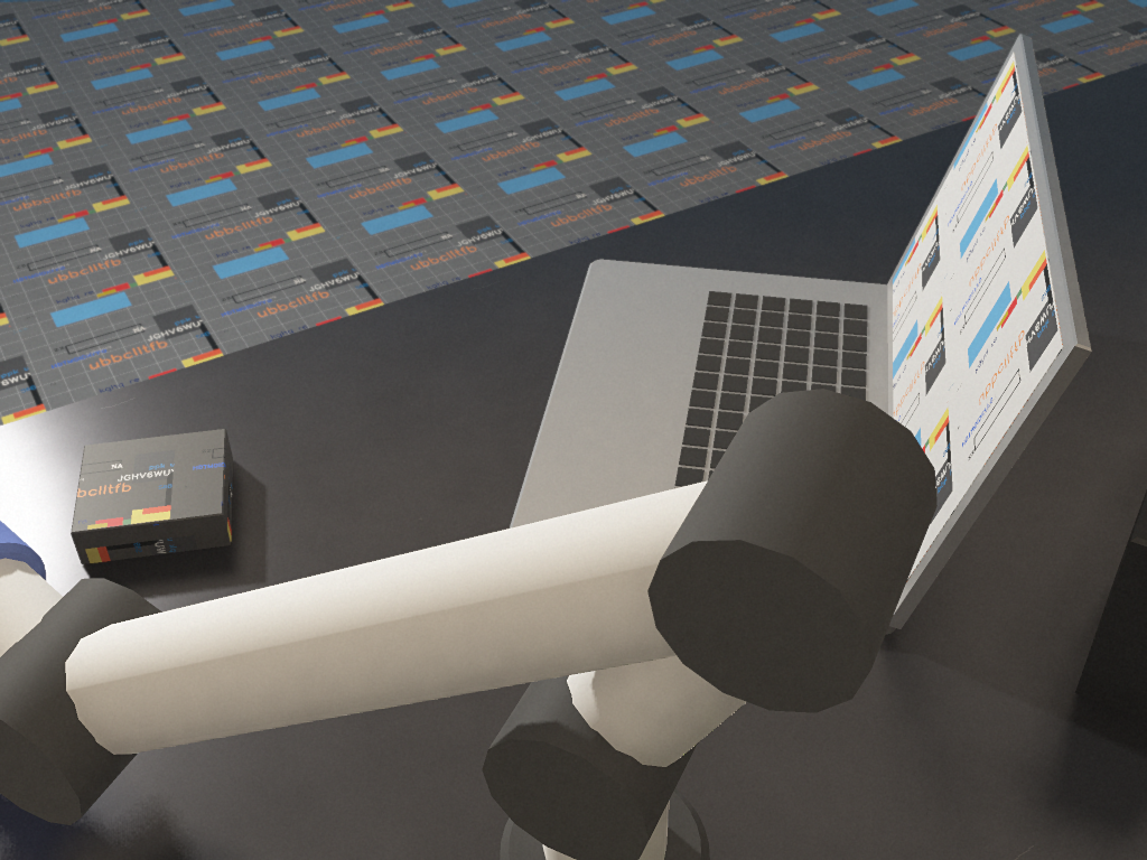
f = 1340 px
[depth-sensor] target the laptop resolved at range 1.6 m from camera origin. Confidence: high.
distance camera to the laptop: 1.6 m.
